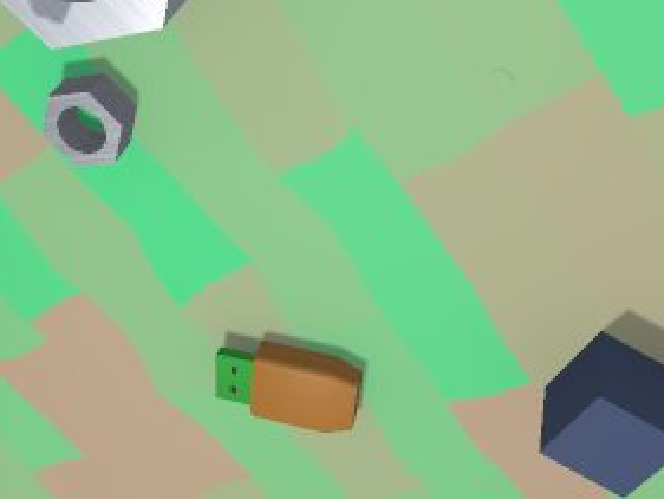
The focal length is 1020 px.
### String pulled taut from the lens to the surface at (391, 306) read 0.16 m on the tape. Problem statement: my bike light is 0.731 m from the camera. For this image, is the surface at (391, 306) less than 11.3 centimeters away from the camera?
No

